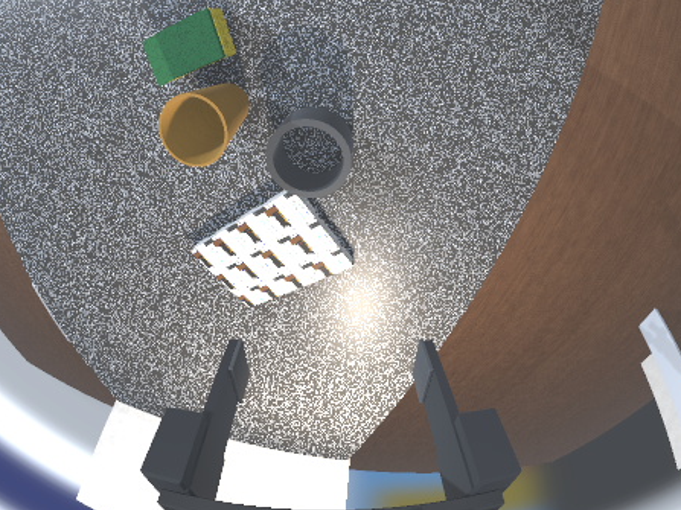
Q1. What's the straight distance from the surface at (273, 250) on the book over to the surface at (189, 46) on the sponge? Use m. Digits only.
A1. 0.292

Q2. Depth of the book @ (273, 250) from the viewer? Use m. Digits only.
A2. 0.462

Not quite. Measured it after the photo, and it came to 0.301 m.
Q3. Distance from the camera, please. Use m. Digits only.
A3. 0.301

